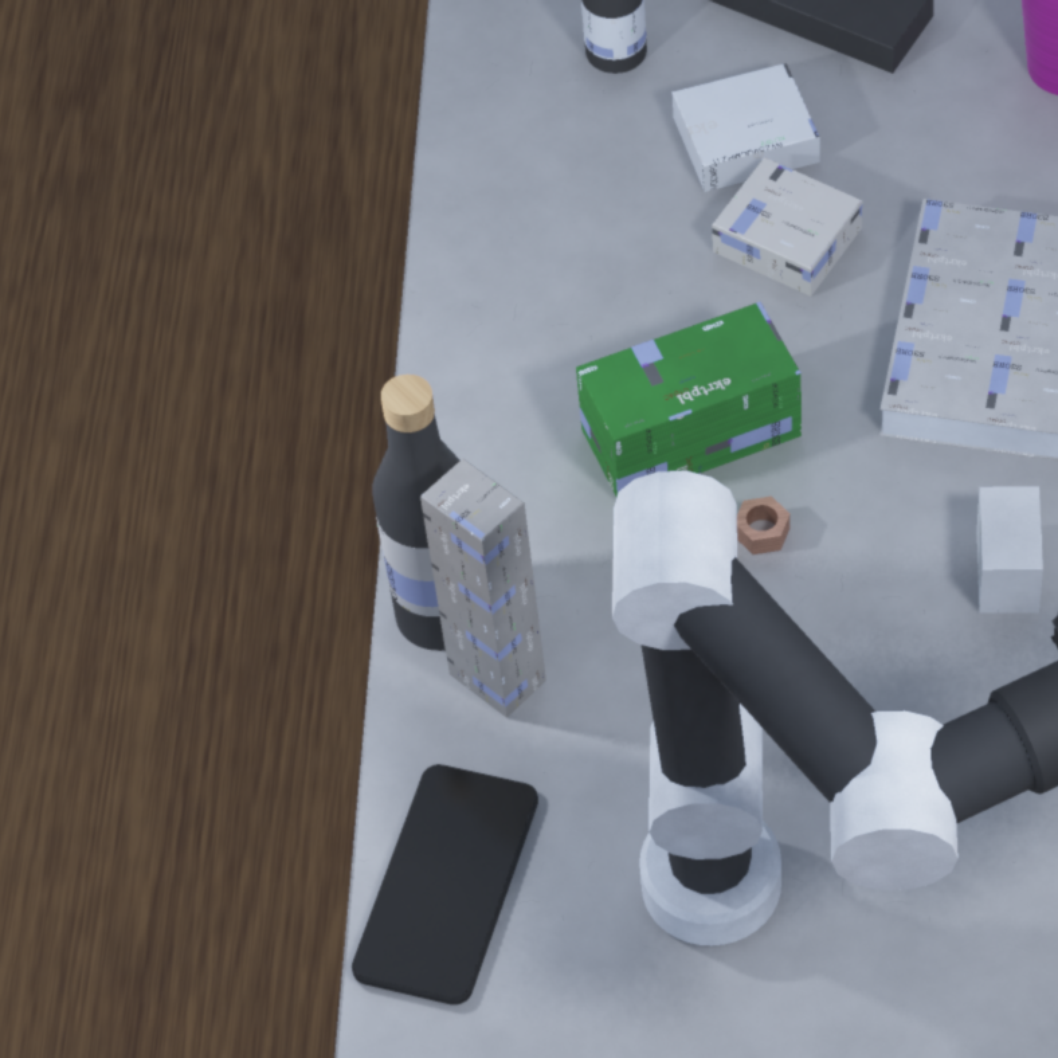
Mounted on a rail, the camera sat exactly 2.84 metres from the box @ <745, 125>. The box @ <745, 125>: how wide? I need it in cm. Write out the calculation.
Distance = 284.0 cm (your figure)
Opposite edges: (684, 143), (808, 110)
Apparent span = √((808 − 684)² + (143 − 110)²) = 128 px
Focal length ≈ 3500 px
Real span = distance × apparent span ÷ focal length = 284.0 × 128 ÷ 3500 = 10.4 cm
